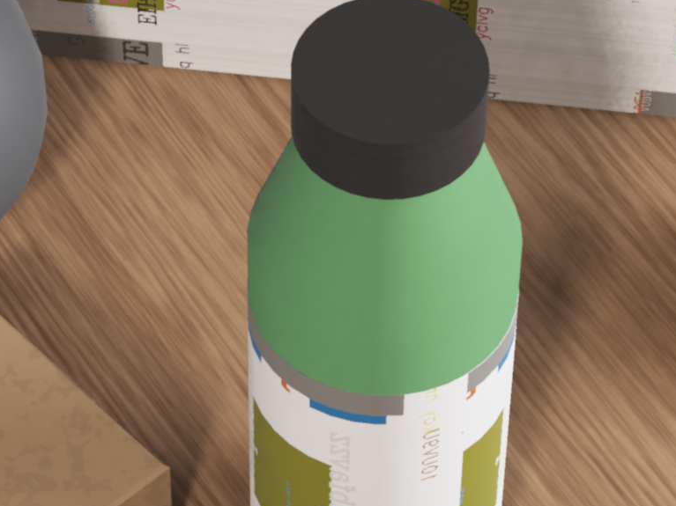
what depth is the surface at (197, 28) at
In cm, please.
Approximately 70.7 centimeters.
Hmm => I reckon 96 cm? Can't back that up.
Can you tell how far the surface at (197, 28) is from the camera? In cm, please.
Approximately 70.7 centimeters.
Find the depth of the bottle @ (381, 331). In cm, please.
Approximately 55.9 centimeters.
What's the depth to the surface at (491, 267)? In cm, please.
Approximately 56.2 centimeters.
